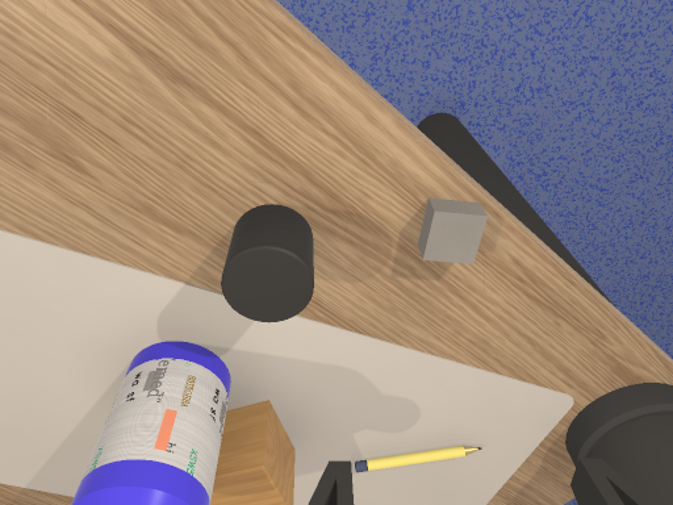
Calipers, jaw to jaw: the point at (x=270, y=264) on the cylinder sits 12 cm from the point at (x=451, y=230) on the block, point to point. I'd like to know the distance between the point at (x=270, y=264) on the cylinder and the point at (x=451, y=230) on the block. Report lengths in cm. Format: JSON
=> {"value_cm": 12}
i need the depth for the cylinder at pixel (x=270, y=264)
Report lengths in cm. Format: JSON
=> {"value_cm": 29.9}
